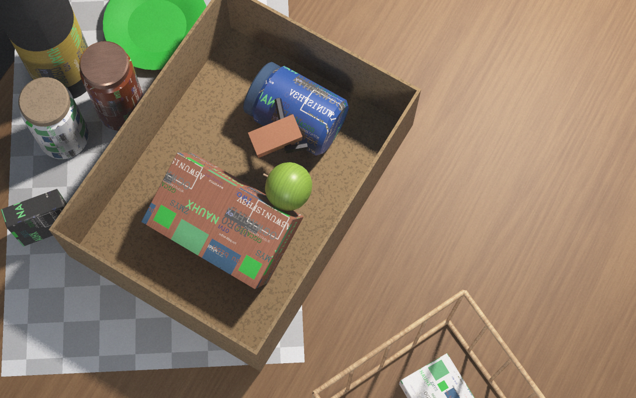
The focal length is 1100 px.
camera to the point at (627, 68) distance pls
156 cm
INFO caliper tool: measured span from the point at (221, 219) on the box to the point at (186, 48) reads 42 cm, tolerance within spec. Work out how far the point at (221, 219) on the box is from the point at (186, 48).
42 cm
